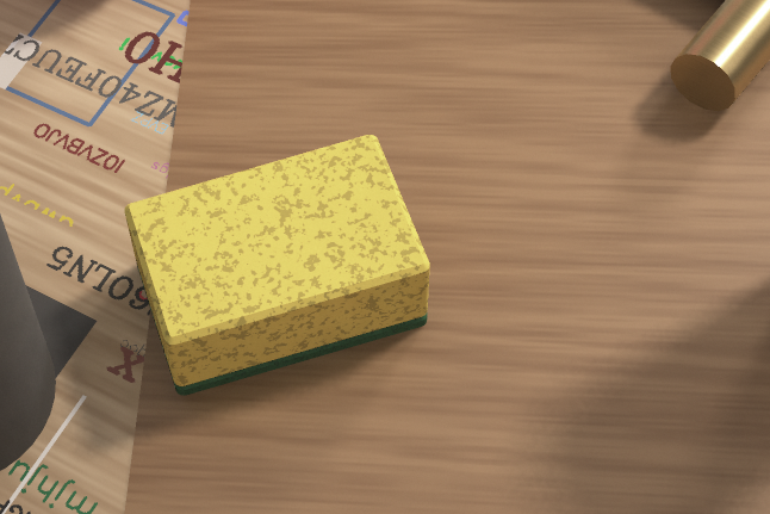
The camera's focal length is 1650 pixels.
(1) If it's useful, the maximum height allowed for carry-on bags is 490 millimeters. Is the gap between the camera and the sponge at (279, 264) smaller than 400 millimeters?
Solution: No
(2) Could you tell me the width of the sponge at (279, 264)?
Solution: Maybe 94 millimeters.
